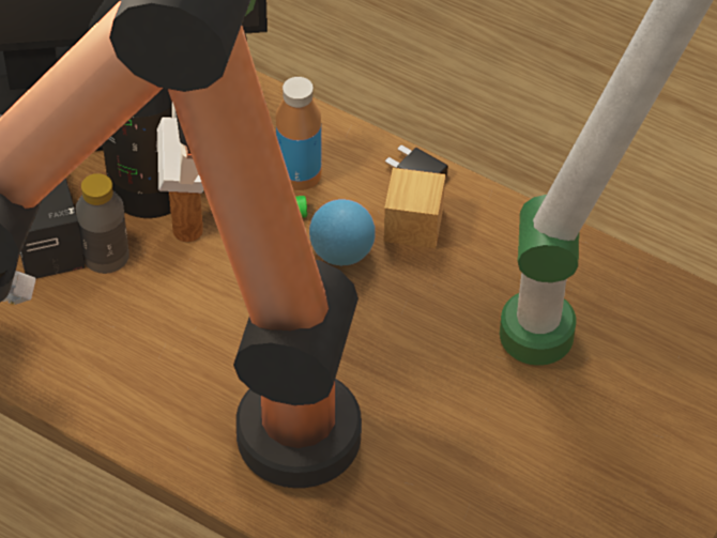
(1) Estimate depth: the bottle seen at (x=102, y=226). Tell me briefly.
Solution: The bottle seen at (x=102, y=226) sits 2.1 m from the camera.
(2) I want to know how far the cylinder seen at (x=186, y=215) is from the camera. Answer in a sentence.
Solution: The camera sees the cylinder seen at (x=186, y=215) at a depth of 2.15 m.
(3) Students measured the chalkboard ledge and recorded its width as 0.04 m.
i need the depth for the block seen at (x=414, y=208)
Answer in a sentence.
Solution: In camera coordinates, the block seen at (x=414, y=208) has a depth of 2.15 m.
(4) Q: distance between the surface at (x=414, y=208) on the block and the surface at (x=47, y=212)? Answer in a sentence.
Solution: In the real scene, the surface at (x=414, y=208) on the block and the surface at (x=47, y=212) are separated by 0.37 m, point to point.
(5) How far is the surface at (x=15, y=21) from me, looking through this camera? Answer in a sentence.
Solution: Seen from the camera, the surface at (x=15, y=21) lies at a depth of 2.21 m.
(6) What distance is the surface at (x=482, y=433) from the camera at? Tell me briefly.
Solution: The depth of the surface at (x=482, y=433) is 2.04 m.
